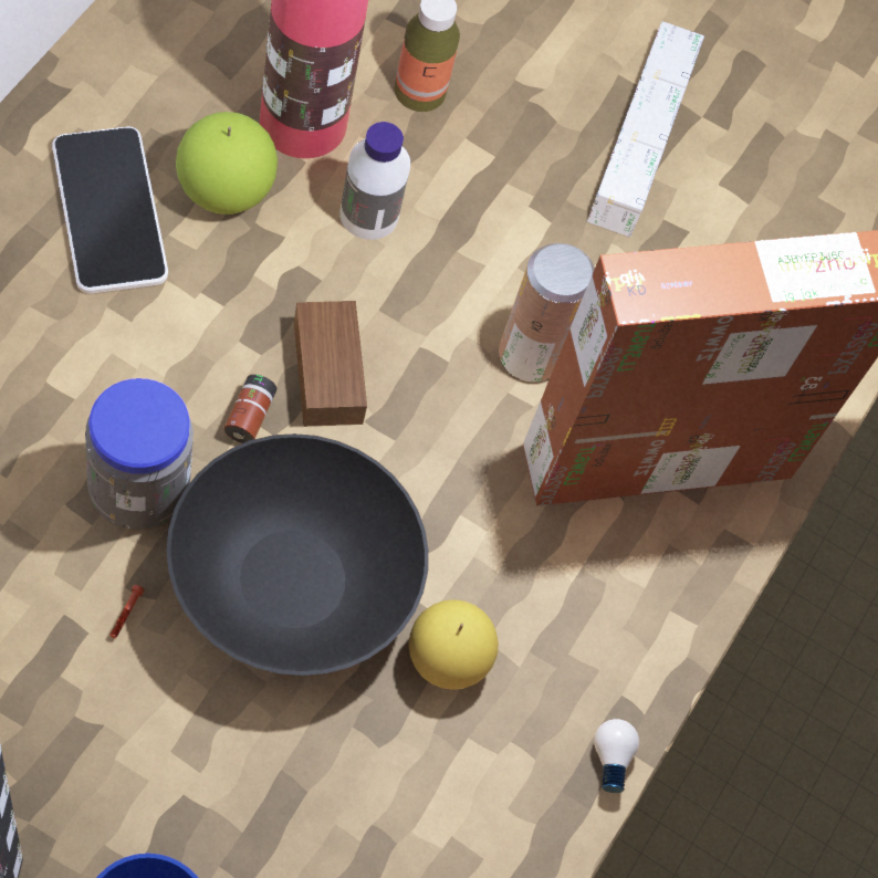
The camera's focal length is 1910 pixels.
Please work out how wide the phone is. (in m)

0.07m.

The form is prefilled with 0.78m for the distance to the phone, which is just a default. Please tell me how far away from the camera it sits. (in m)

1.59m.

